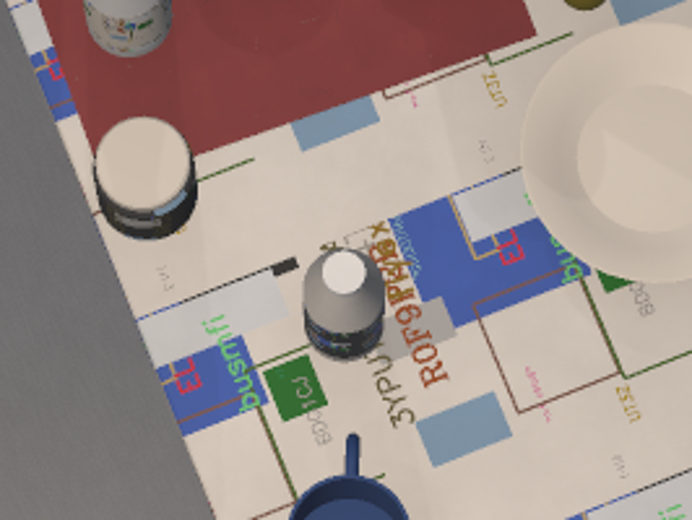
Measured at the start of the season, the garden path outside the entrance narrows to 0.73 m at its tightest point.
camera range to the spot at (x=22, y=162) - 4.67 m
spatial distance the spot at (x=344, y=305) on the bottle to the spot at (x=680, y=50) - 0.35 m
